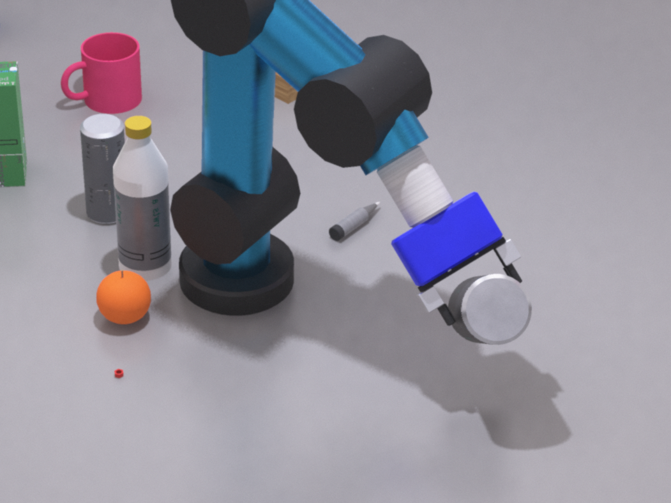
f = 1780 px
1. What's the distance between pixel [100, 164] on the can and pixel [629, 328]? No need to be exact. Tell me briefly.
That's roughly 2 ft.
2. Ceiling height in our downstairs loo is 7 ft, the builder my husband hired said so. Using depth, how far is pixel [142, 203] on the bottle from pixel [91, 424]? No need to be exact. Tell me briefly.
Straight line: 1 ft.
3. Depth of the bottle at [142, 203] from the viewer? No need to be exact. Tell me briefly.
7 ft.
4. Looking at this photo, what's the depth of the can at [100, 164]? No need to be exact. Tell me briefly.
About 7 ft from the camera.
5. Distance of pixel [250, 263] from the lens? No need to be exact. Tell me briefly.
Its depth is about 7 ft.
